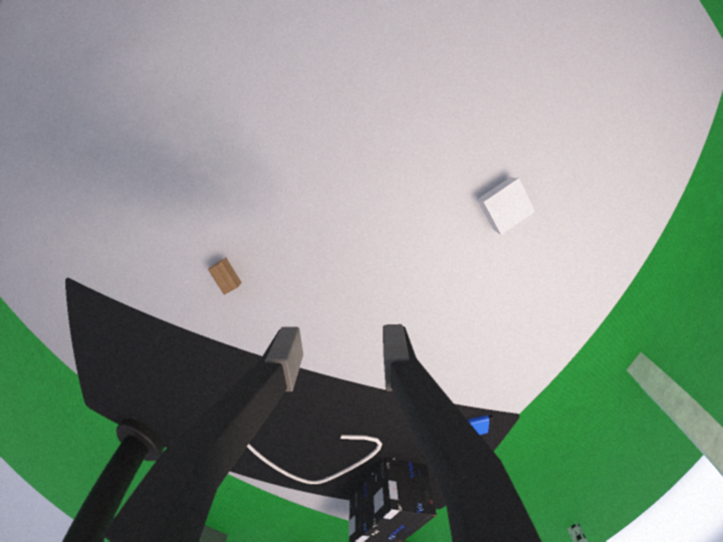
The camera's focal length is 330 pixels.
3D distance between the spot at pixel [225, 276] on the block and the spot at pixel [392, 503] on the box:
34 centimeters.
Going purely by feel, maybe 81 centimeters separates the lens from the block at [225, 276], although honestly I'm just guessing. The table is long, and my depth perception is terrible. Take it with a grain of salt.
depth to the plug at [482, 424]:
39 centimeters.
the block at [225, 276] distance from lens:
31 centimeters.
